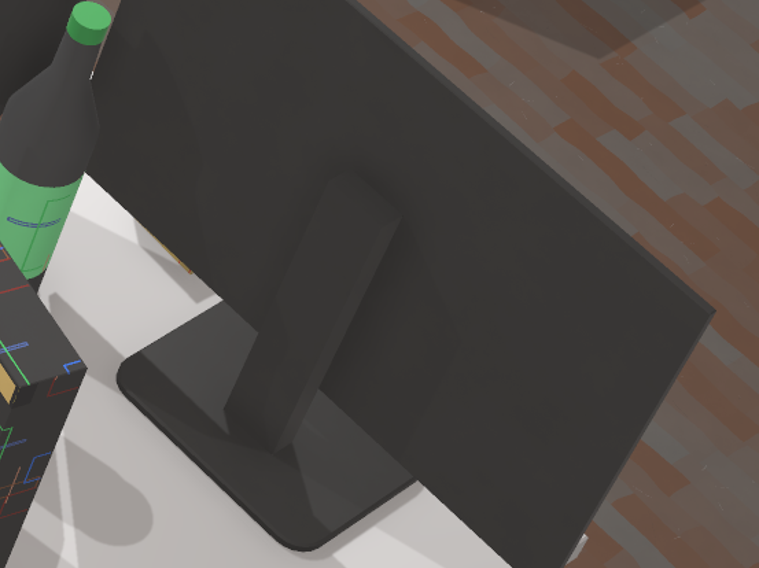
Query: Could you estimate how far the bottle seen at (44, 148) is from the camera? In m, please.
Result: Somewhere near 2.76 m.
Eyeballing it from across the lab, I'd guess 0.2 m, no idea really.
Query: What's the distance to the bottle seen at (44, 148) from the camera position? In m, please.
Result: I'd estimate 2.76 m.
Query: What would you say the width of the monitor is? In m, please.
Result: I'd put it at 0.53 m.
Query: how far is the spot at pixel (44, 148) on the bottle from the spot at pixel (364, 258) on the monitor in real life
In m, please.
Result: roughly 0.26 m
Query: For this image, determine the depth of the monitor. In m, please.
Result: About 2.68 m from the camera.
